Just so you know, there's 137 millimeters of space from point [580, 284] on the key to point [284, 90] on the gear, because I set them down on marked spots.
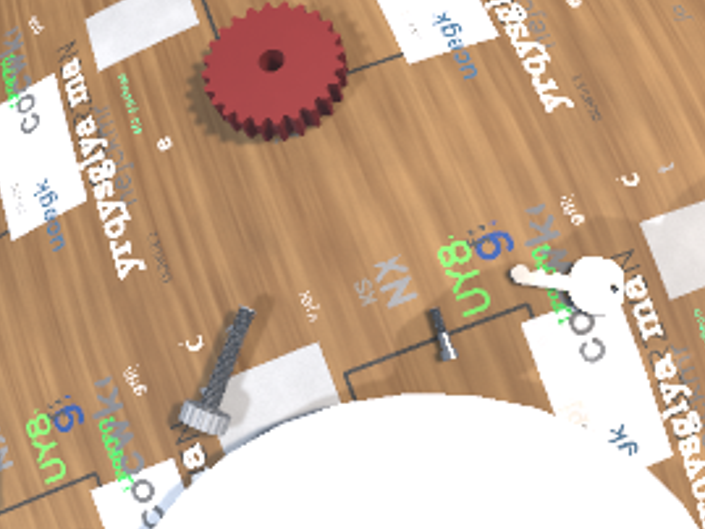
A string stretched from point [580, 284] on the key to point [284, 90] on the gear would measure 137 millimeters.
